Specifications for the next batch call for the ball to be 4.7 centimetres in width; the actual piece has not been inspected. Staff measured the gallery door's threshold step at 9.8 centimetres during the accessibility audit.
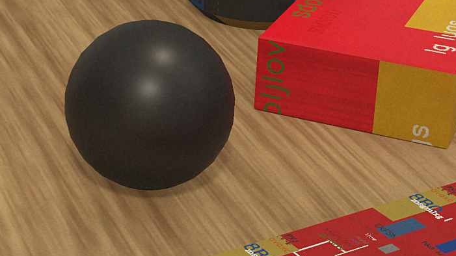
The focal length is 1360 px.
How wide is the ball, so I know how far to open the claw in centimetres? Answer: 5.5 centimetres.
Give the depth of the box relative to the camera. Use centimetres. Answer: 48.6 centimetres.
